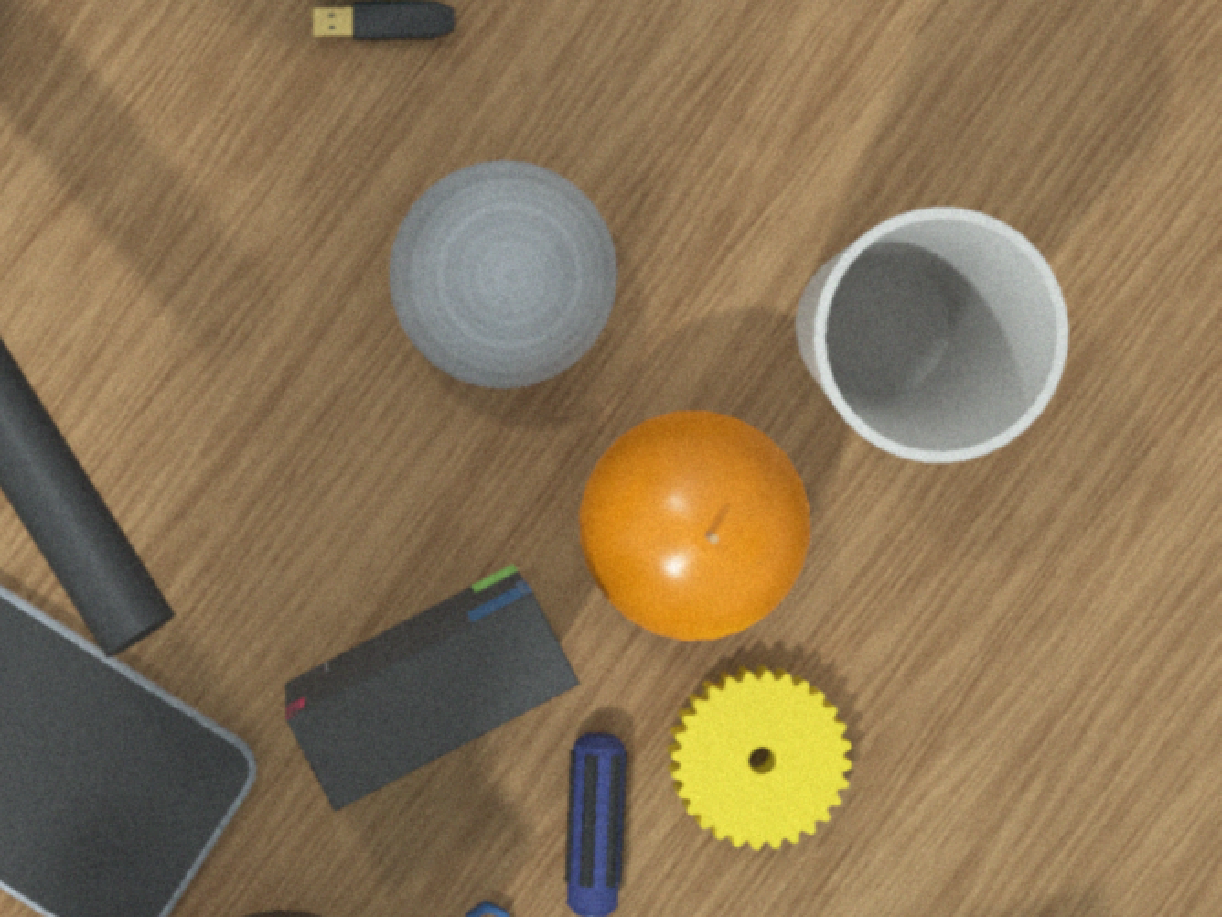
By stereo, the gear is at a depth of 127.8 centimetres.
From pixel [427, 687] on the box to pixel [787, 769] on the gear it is 18 centimetres.
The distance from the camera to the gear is 127.8 centimetres.
